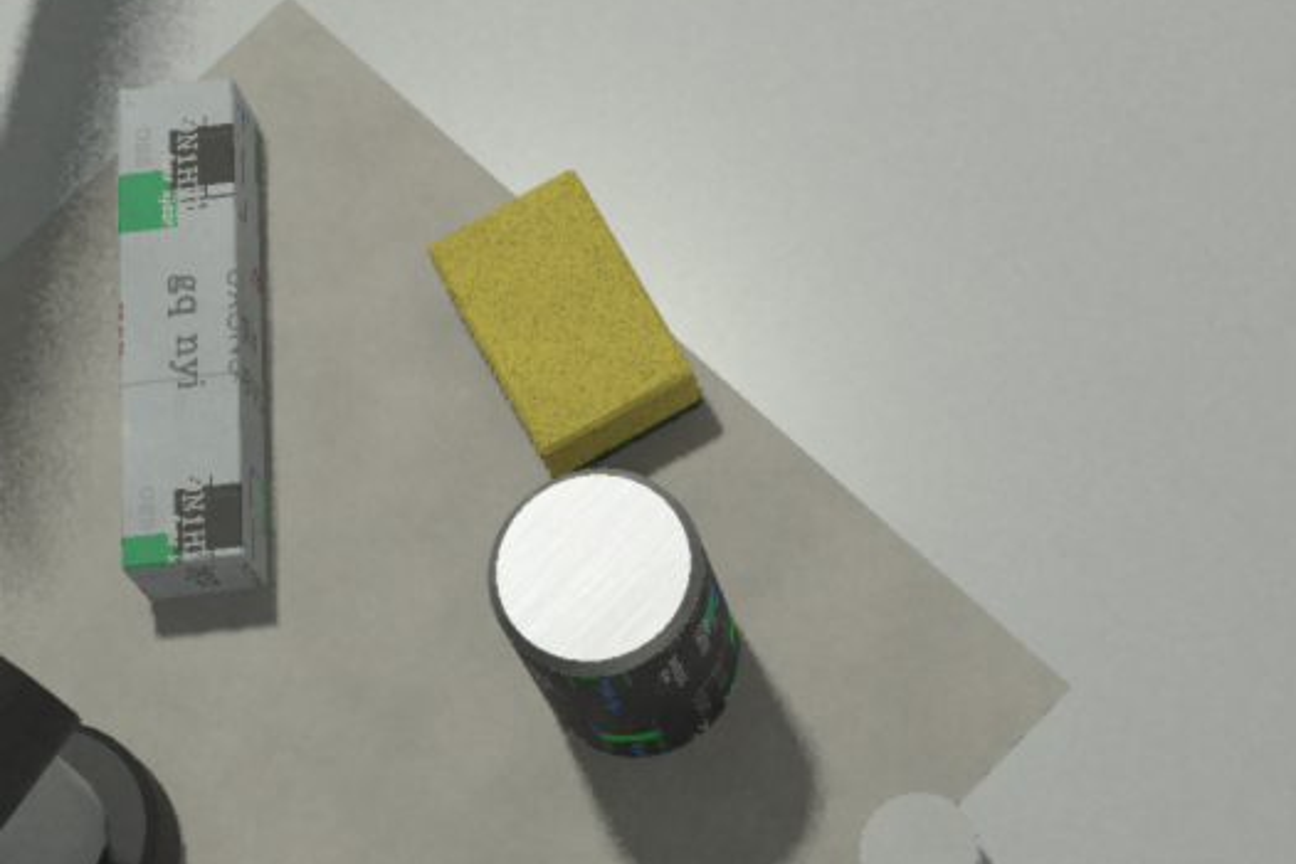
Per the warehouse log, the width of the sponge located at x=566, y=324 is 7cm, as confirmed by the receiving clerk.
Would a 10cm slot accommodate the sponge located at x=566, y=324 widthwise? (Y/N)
Y
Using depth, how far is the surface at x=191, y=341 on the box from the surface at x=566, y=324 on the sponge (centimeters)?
16cm
